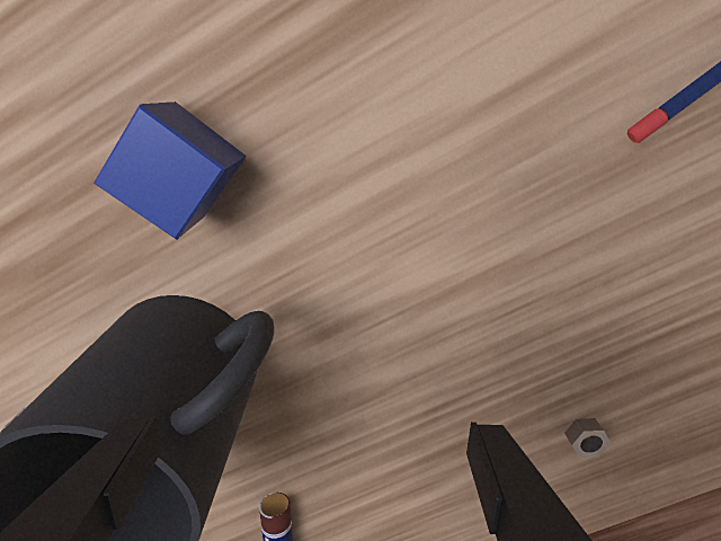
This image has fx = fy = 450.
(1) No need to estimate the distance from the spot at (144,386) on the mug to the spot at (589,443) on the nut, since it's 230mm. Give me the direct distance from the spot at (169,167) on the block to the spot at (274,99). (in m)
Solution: 0.053 m
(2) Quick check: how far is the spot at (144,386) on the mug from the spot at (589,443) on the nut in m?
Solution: 0.23 m
